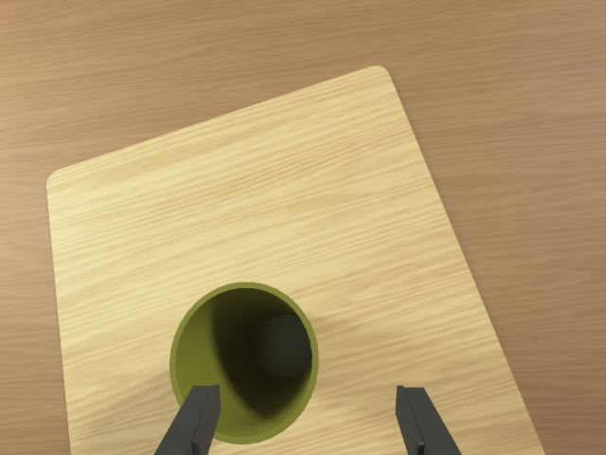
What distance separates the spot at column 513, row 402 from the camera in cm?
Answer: 25.3
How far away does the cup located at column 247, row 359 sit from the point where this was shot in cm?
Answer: 26.3
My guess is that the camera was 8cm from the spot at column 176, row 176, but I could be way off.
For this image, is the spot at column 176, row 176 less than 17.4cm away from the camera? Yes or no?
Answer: No.
